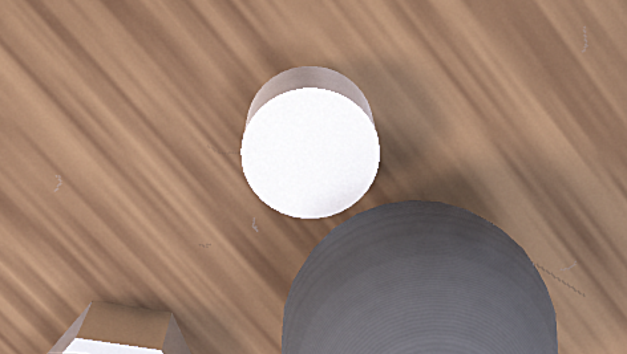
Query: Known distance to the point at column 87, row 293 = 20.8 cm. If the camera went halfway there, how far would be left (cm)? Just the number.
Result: 10.4
